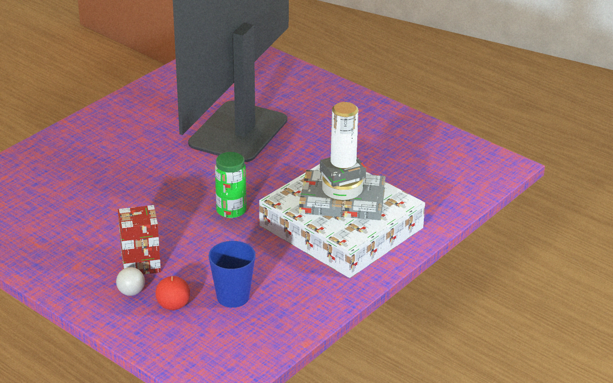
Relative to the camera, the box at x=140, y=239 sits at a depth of 2.7 meters.
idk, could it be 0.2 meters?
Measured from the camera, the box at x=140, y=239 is 2.7 meters away.
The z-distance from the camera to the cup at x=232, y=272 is 2.6 meters.
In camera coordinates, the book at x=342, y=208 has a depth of 2.8 meters.
